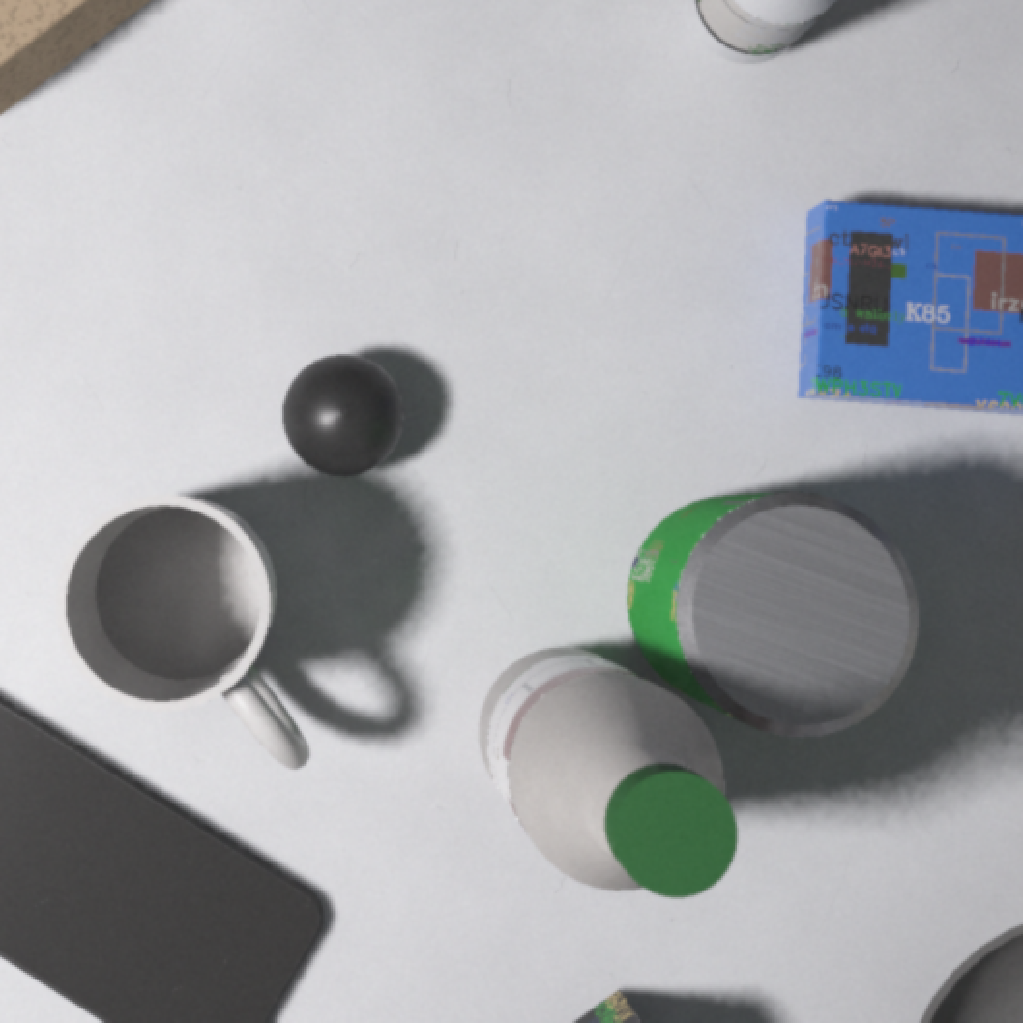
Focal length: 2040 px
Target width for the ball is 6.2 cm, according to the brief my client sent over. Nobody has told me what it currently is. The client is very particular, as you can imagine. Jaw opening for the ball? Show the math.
Distance from the camera ≈ 69.9 cm
Edges: (283, 414), (403, 414)
Span in the image = 403 - 283 = 120 px
Real span = distance from the camera * span in the image / focal length = 69.9 * 120 / 2040 = 4.1 cm
